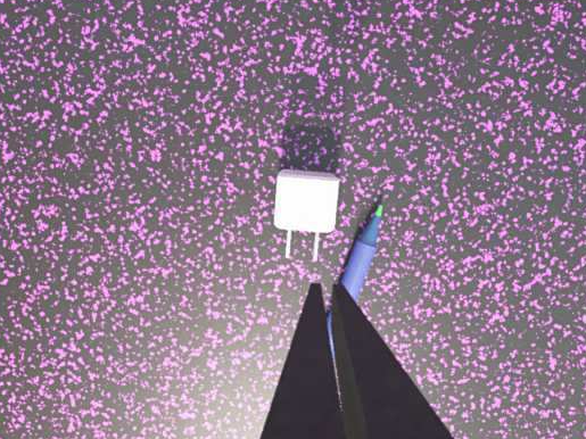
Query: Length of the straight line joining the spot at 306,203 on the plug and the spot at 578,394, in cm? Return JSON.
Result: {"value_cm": 17}
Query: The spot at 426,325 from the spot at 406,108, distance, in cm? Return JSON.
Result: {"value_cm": 11}
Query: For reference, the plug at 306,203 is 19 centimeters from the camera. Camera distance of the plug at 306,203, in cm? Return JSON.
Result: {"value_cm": 19}
